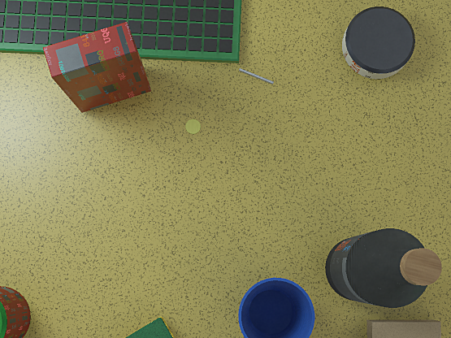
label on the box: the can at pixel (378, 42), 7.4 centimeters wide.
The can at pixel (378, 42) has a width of 7.4 centimeters.
